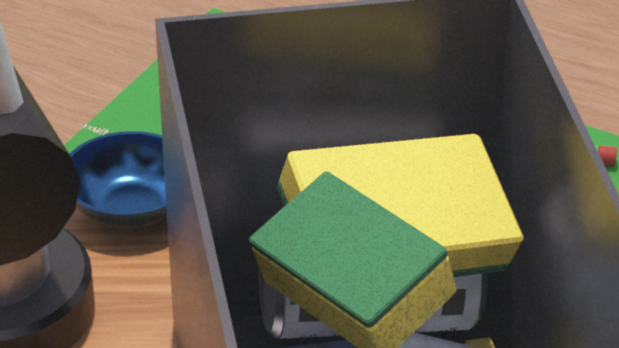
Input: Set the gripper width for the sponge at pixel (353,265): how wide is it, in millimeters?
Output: around 64 mm
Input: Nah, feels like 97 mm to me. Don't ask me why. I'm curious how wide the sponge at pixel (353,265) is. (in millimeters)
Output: around 64 mm
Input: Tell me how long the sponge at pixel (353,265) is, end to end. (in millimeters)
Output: around 92 mm
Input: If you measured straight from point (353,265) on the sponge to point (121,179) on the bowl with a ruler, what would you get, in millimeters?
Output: around 383 mm
